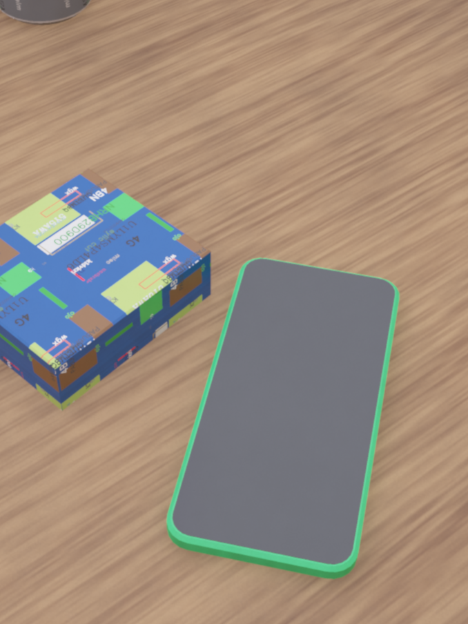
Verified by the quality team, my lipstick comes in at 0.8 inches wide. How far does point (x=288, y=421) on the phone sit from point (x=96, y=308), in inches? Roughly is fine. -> The vector from point (x=288, y=421) on the phone to point (x=96, y=308) has a length of 3 inches.
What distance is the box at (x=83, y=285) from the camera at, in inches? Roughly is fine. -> The depth of the box at (x=83, y=285) is 17 inches.
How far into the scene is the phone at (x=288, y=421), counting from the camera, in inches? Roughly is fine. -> Seen from the camera, the phone at (x=288, y=421) lies at a depth of 16 inches.
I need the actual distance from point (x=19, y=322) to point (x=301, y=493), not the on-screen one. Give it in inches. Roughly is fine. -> From point (x=19, y=322) to point (x=301, y=493) it is 5 inches.
